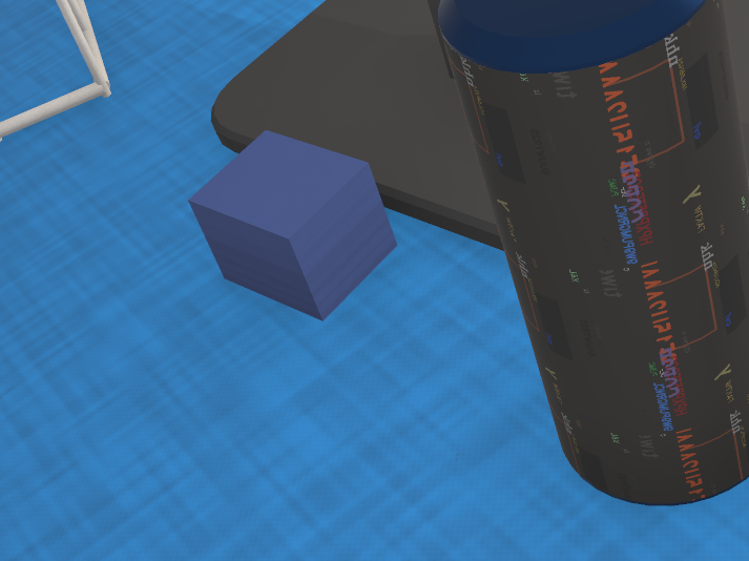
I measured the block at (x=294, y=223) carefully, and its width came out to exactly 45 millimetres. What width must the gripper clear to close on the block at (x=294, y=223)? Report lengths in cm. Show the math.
Physical span = 4.5 cm, as given
Answer: 4.5 cm
